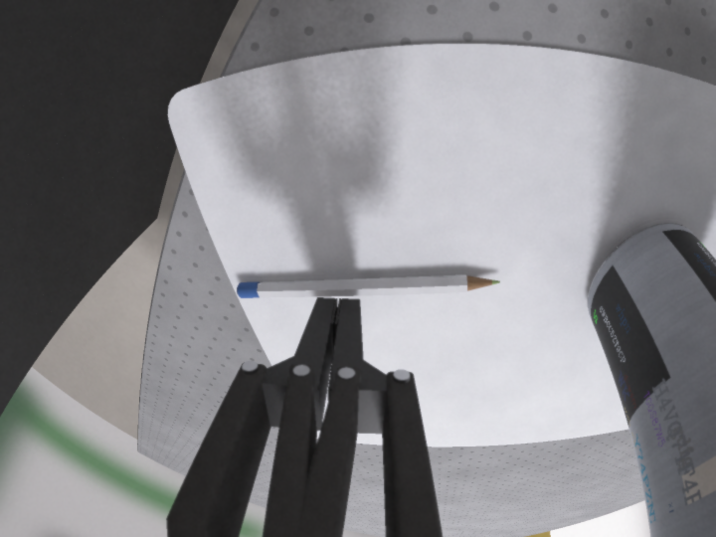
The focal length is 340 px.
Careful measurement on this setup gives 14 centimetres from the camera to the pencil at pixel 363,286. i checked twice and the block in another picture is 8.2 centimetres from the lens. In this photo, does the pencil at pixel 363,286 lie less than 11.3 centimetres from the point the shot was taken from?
No
